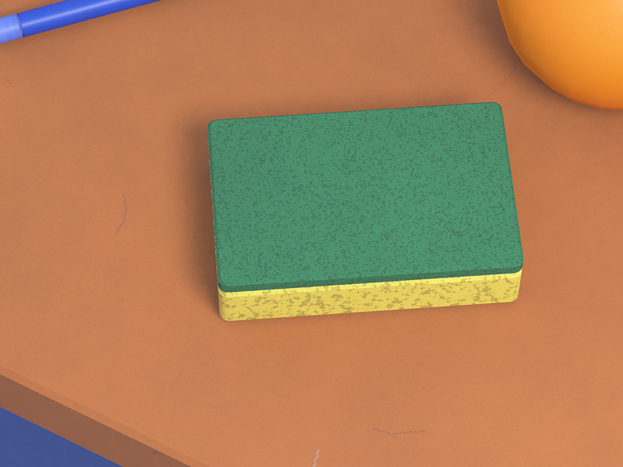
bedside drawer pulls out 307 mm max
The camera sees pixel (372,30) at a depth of 845 mm.
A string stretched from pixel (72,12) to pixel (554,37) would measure 172 mm.
